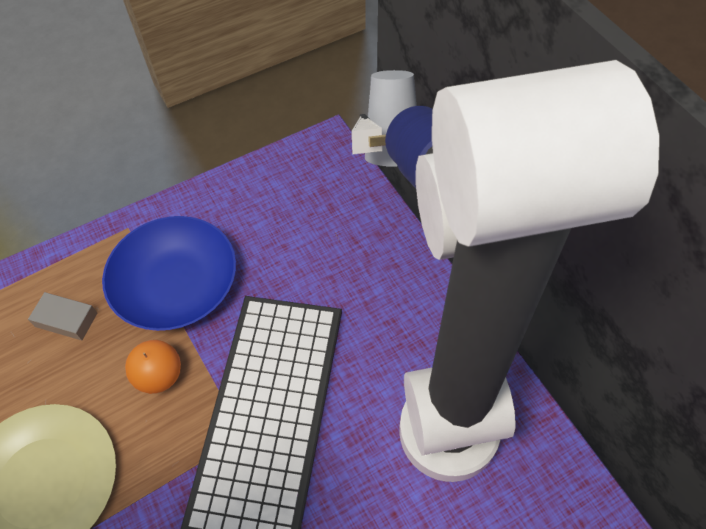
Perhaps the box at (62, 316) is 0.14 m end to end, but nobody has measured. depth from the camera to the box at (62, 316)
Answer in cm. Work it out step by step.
Real span ≈ 7.5 cm
Opposite edges: (35, 308), (90, 324)
Apparent span = sqrt((90 - 35)^2 + (324 - 308)^2) = 57 px
Focal length ≈ 680 px
Depth = focal length * real span / apparent span = 680 * 7.5 / 57 = 89.5 cm
